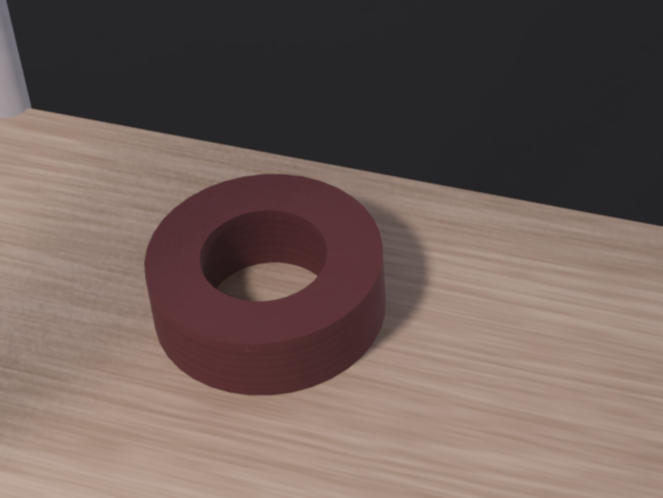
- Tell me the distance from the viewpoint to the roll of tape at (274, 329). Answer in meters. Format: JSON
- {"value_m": 0.42}
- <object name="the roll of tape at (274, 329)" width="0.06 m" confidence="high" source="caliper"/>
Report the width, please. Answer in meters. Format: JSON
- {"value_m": 0.06}
